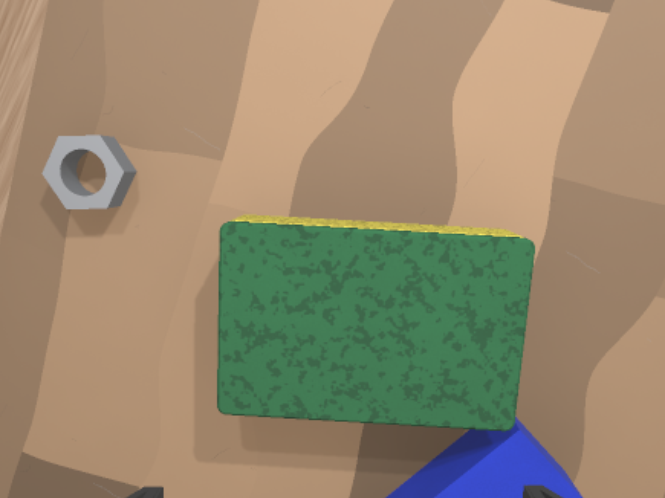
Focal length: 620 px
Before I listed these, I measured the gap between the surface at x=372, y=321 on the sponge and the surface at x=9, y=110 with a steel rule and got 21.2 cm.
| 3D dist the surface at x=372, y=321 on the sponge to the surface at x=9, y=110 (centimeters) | 21.2 |
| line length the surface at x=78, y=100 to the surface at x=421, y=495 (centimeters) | 26.6 |
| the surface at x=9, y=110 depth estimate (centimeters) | 32.3 |
